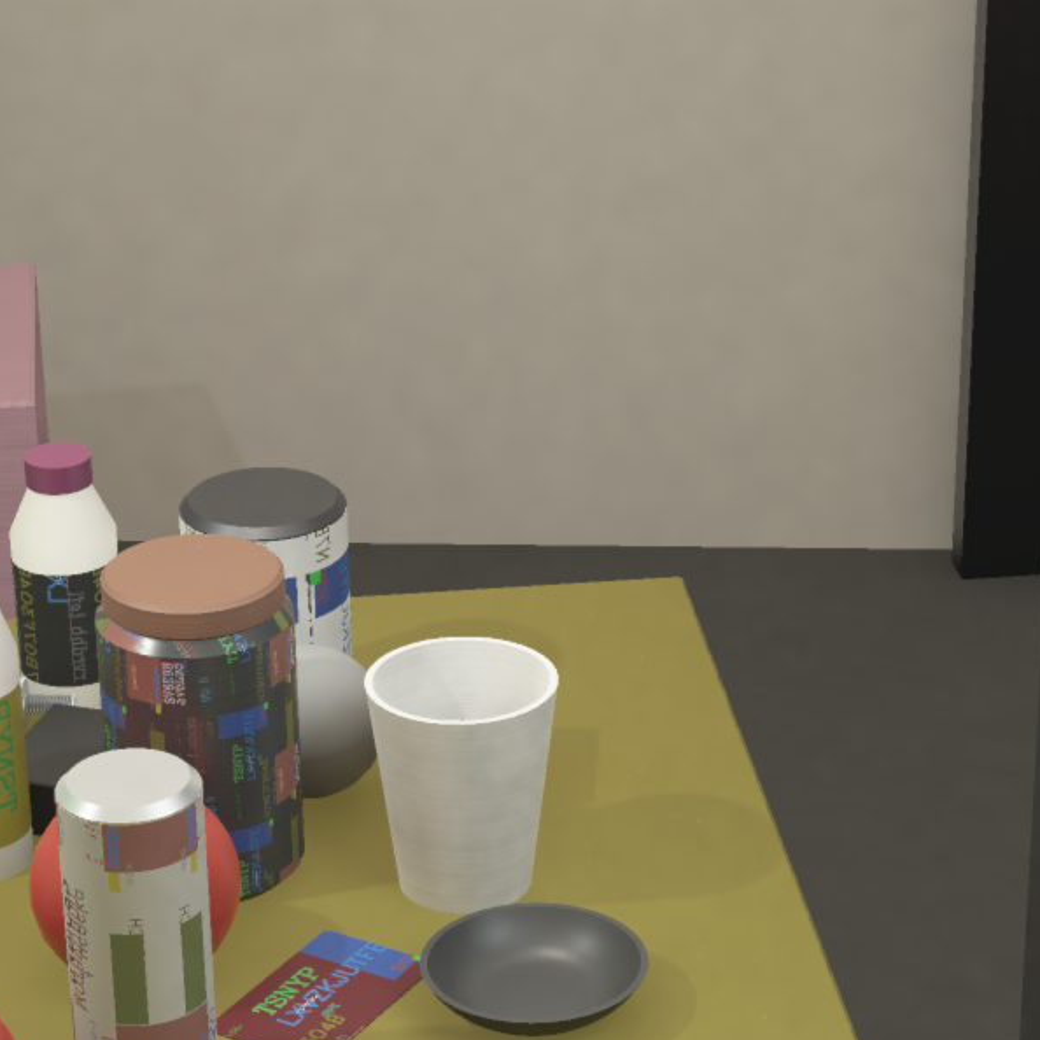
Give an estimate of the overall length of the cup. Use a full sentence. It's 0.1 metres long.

The true length of the cup, not its pixel size, is 0.1 metres.

